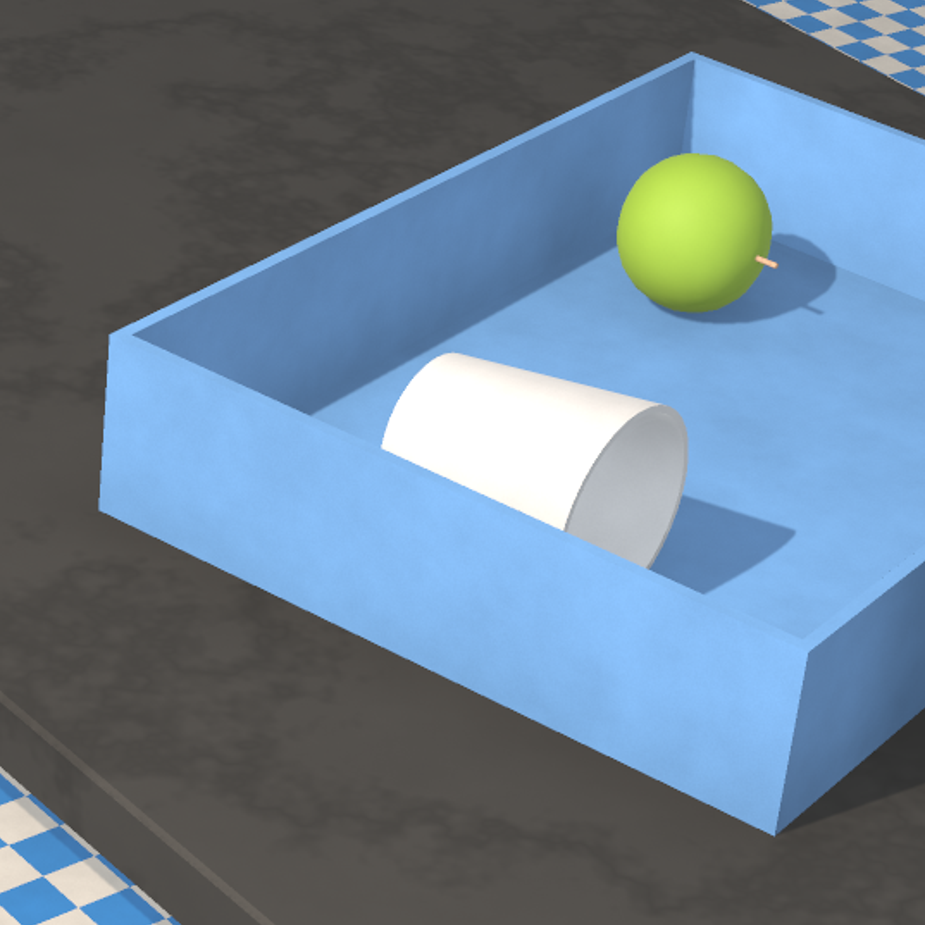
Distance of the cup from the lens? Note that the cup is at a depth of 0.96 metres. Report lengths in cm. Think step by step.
Depth: about 96.0 cm (as stated)
So the depth is 96.0 cm.
